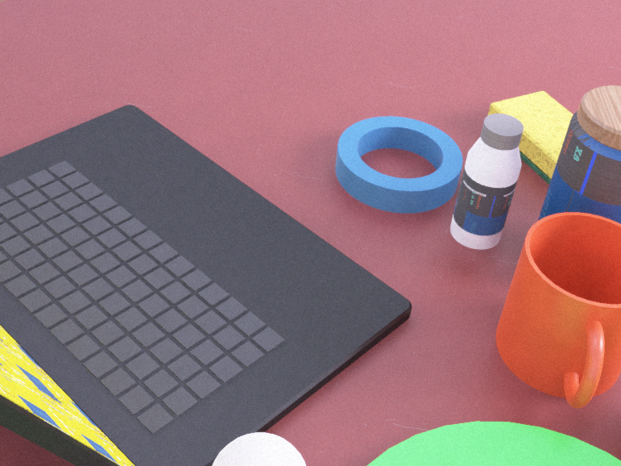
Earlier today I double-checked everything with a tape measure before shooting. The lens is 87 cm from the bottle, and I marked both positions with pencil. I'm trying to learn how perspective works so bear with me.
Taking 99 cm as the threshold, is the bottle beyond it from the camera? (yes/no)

no

